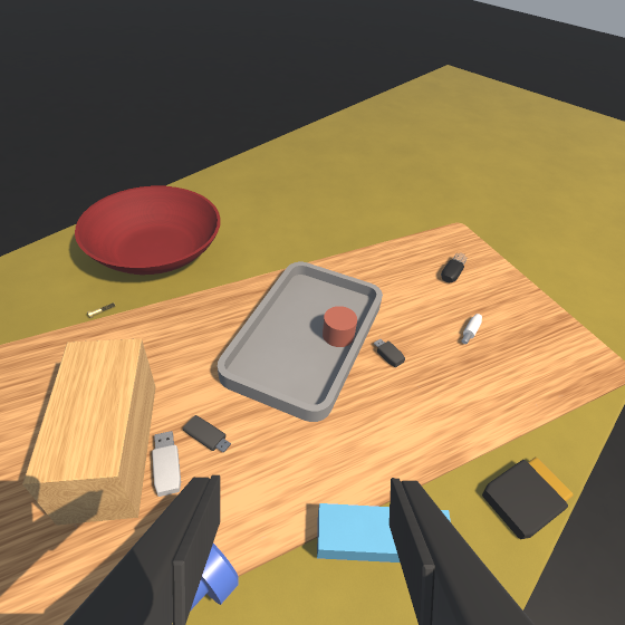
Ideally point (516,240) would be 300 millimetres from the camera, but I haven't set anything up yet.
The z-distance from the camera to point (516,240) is 530 millimetres.
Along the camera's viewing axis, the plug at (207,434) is 330 millimetres out.
